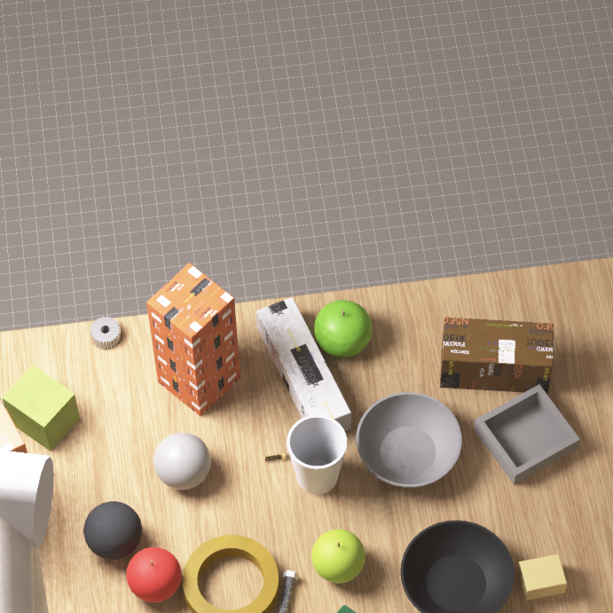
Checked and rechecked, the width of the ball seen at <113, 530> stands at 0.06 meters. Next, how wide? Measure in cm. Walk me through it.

Physical span = 6.0 cm (given)
There's nothing to calculate: the width is 6.0 cm.
